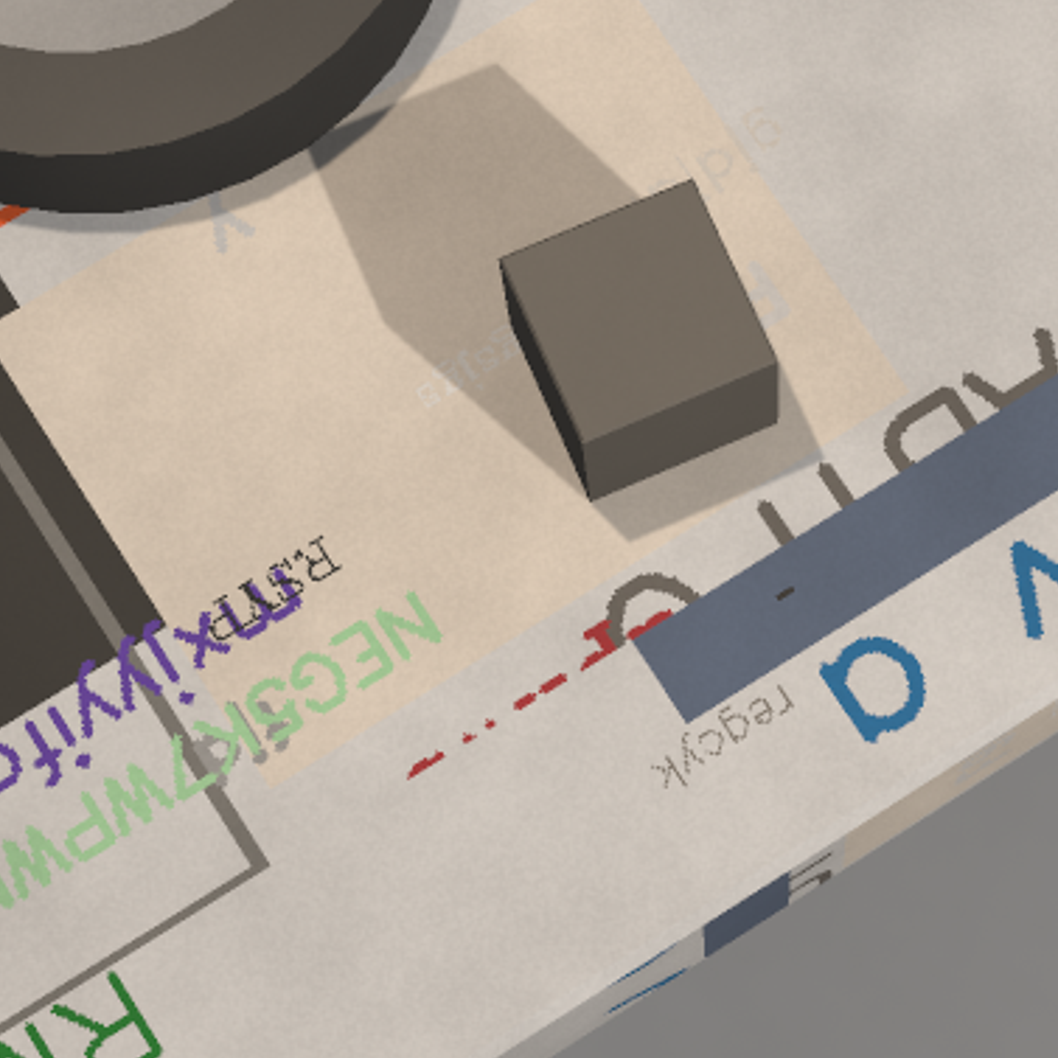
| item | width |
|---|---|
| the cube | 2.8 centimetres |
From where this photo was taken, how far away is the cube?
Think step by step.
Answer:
Physical size ≈ 2.8 cm (as stated)
Edges: (536, 384), (745, 295)
Size in pixels = √((745 − 536)² + (384 − 295)²) = 227 px
Focal length ≈ 4290 px
Distance = focal length × physical size / size in pixels = 4290 × 2.8 / 227 = 52.9 cm
